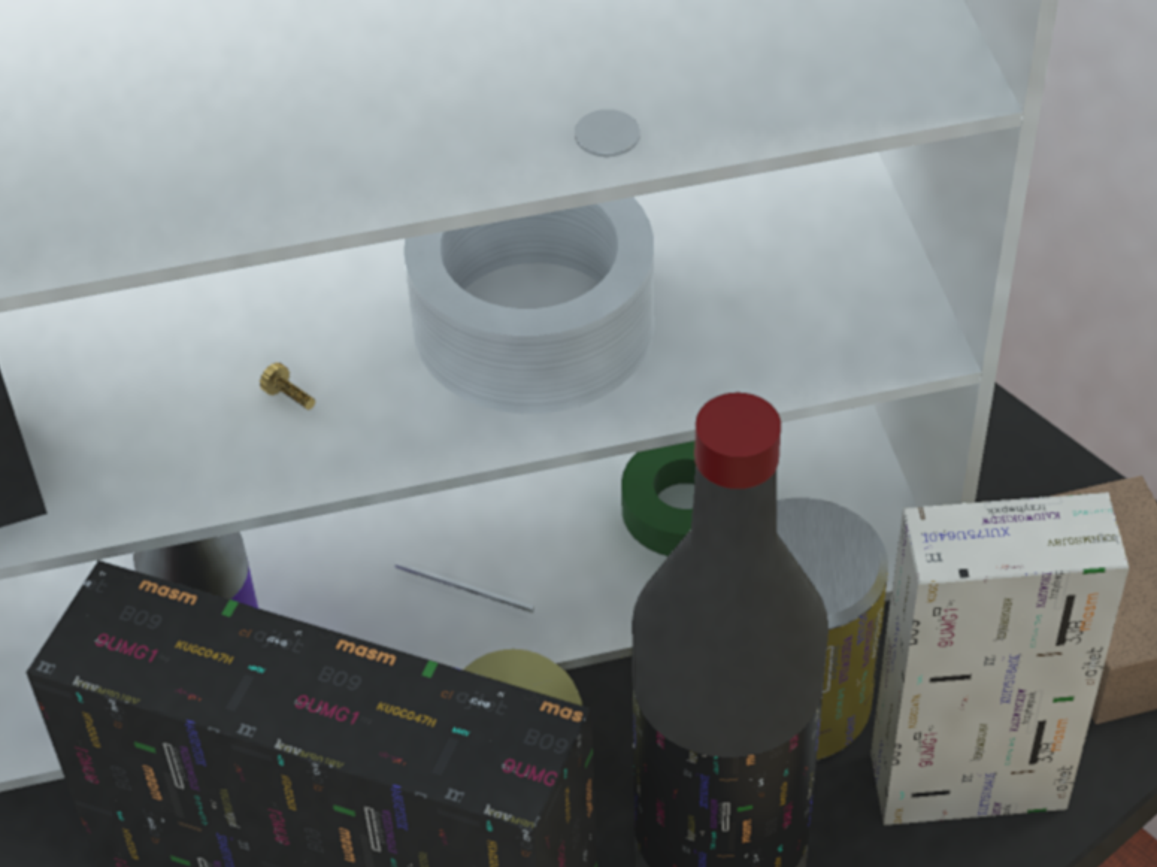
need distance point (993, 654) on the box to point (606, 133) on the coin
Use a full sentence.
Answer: Taking depth into account, point (993, 654) on the box and point (606, 133) on the coin are 0.264 meters apart.
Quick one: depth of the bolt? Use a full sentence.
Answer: The camera depth at the bolt is 1.021 meters.
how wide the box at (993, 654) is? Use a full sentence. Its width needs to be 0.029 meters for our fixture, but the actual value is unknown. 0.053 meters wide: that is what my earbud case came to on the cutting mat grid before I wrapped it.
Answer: Edge to edge, the box at (993, 654) spans 0.091 meters.
